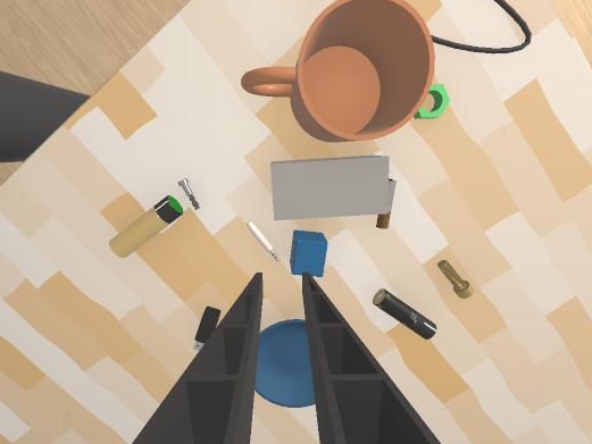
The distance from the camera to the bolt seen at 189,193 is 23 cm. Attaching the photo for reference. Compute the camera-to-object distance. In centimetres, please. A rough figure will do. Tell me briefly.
Depth: 23 cm.

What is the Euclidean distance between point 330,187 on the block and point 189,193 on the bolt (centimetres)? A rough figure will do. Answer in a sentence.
It comes to 10 cm.

